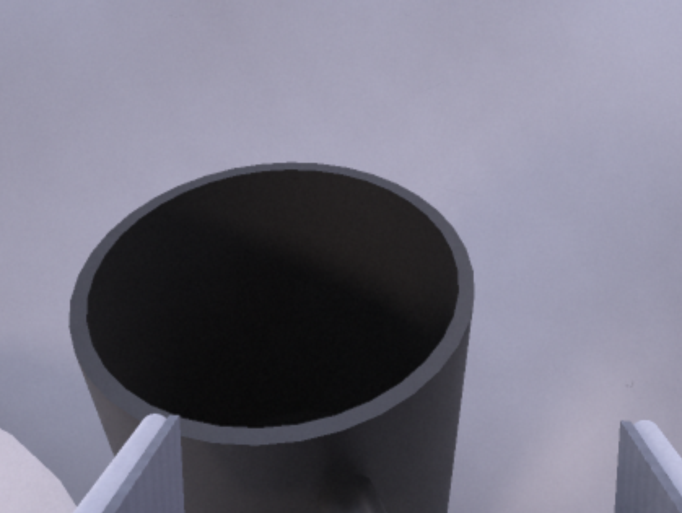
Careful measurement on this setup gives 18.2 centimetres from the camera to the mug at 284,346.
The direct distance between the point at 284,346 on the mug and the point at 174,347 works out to 3.1 centimetres.
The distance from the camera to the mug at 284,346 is 18.2 centimetres.
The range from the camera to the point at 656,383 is 20.7 centimetres.
